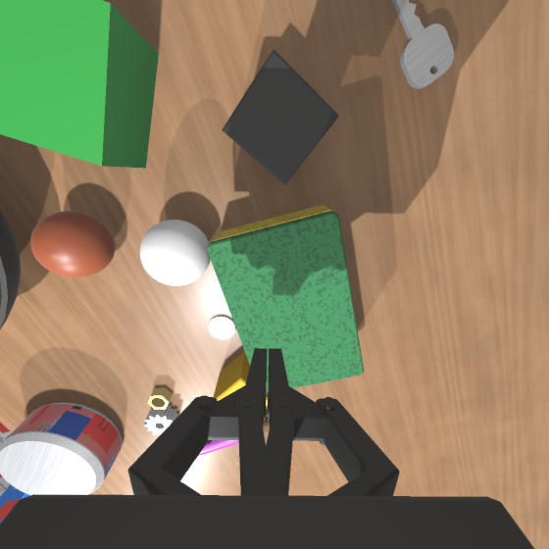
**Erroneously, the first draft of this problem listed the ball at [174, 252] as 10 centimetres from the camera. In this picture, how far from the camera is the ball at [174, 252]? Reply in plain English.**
Its depth is about 13 centimetres.

